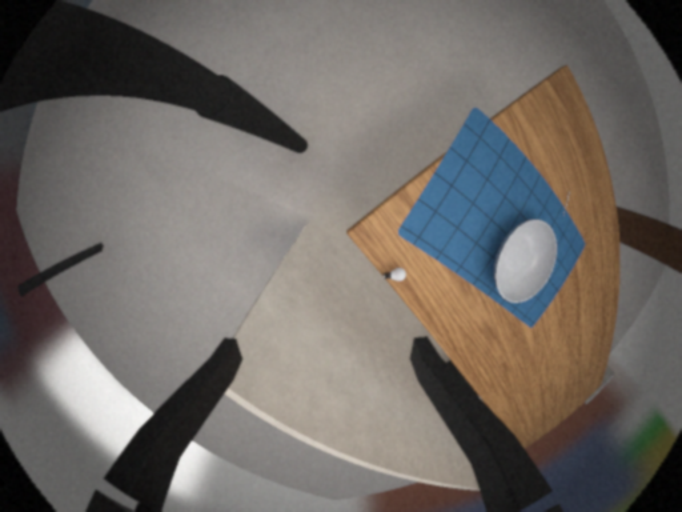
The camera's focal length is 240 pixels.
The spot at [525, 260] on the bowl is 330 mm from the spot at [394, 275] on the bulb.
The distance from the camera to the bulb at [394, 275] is 432 mm.
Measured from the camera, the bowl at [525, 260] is 437 mm away.
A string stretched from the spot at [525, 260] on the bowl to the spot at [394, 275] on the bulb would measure 330 mm.
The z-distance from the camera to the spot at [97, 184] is 1206 mm.
